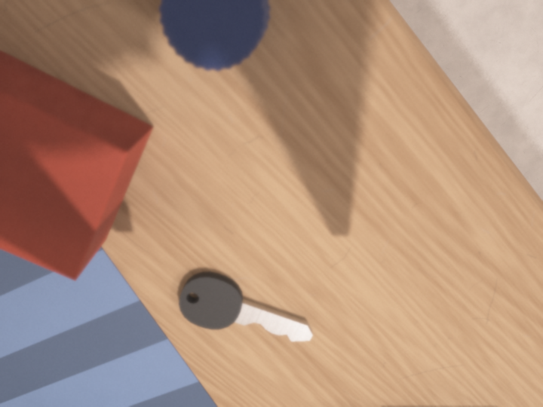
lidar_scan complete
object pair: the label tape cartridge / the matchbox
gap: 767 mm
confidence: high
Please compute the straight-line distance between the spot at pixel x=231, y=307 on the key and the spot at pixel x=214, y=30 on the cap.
86 mm

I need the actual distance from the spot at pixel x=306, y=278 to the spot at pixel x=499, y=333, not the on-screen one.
65 mm

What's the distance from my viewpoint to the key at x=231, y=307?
145 mm

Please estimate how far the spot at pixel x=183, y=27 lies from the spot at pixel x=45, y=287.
100 mm

